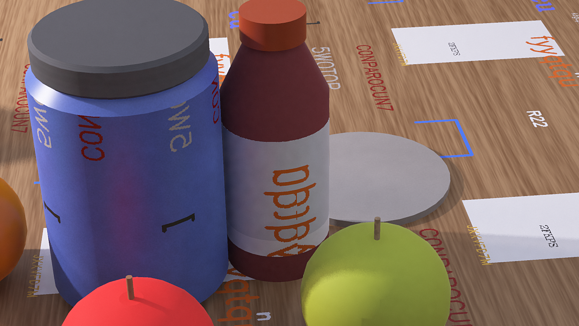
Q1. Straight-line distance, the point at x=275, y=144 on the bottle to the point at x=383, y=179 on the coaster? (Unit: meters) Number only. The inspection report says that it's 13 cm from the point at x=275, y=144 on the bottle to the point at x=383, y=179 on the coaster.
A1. 0.13

